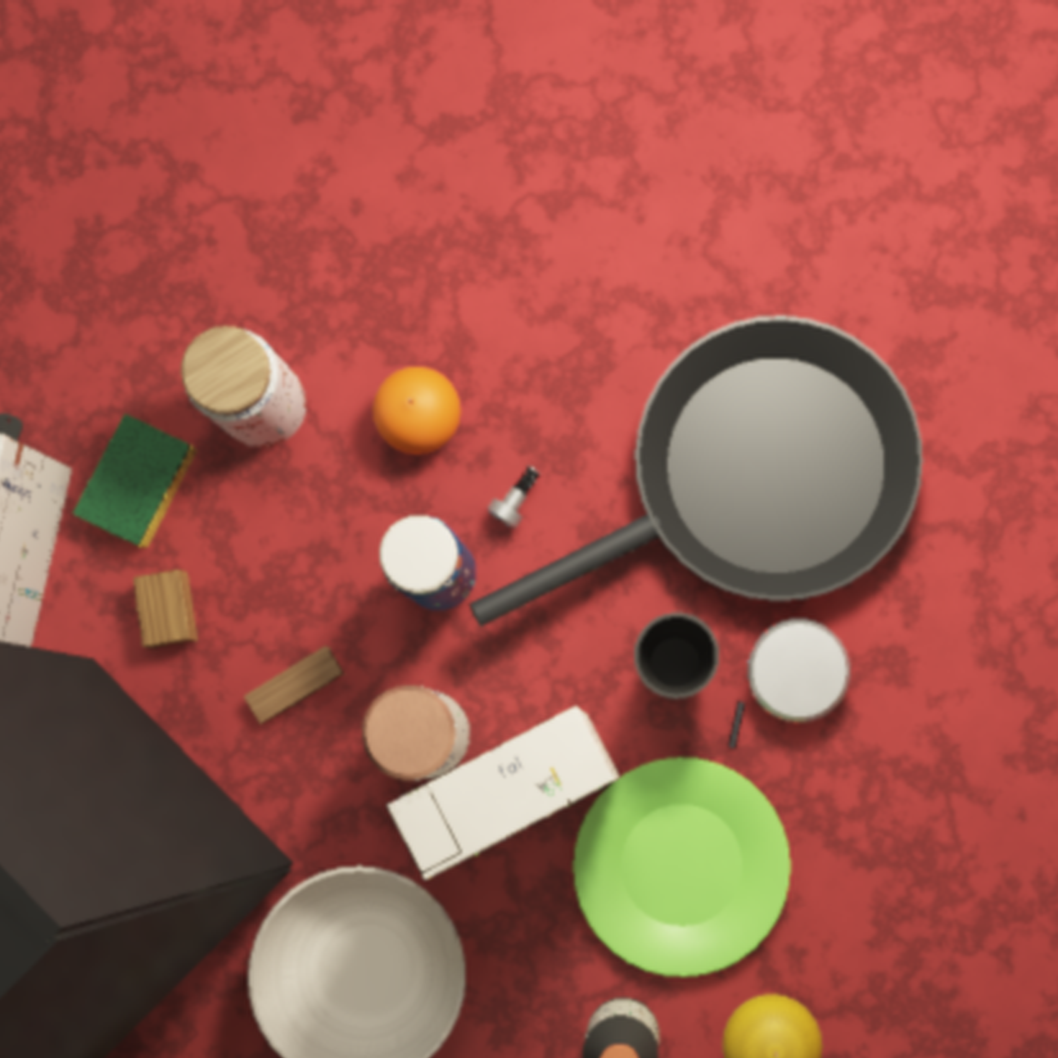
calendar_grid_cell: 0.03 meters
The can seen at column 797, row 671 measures 0.08 meters across.
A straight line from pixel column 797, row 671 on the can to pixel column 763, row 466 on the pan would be 0.18 meters long.
